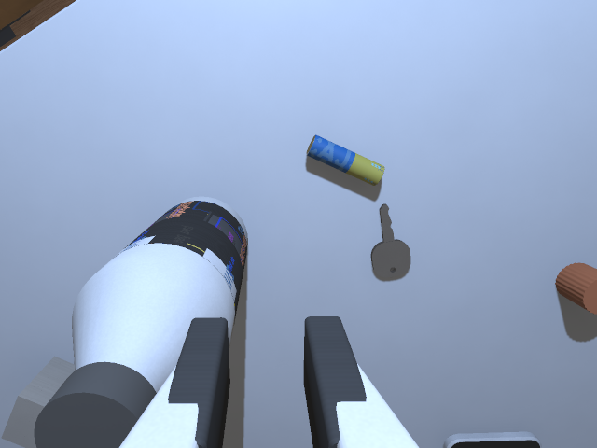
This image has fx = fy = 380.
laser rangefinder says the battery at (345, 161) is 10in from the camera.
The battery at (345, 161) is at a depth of 10in.
